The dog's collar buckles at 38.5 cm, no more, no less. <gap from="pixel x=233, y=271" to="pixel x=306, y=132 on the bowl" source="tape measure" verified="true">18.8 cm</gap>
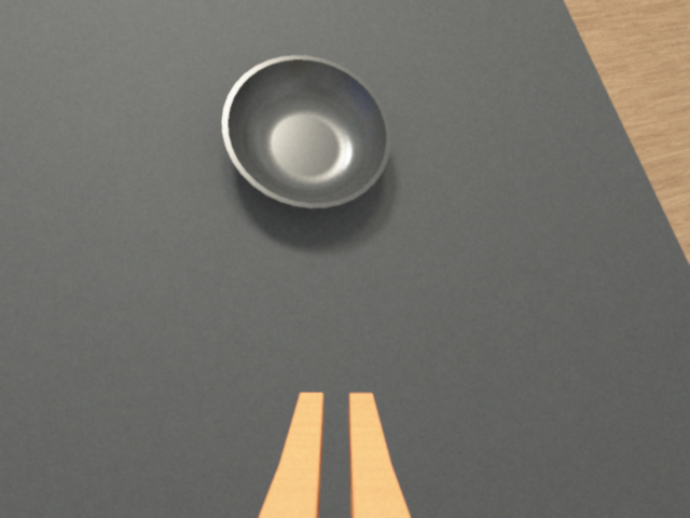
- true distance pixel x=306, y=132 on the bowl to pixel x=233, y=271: 18.8 cm
